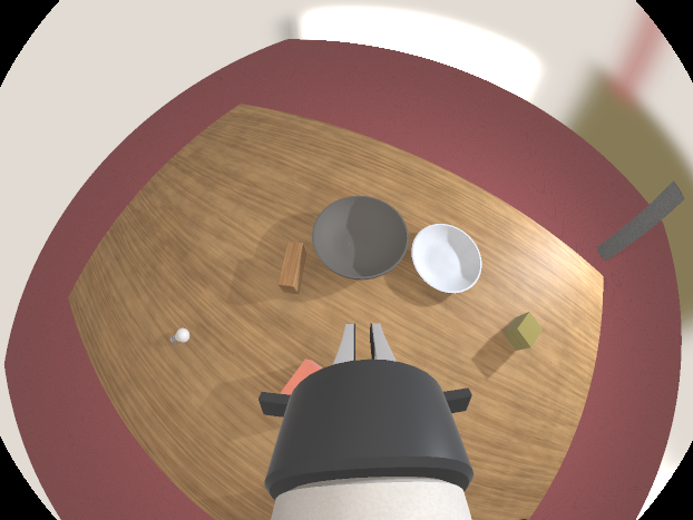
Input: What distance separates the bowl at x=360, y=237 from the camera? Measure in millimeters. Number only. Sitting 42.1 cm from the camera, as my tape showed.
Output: 421
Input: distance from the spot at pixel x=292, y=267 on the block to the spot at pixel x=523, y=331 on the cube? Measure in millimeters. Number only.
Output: 381
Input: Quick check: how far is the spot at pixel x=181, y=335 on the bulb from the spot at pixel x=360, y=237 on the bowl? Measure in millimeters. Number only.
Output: 357
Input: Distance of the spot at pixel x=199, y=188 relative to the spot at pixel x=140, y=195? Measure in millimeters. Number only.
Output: 242
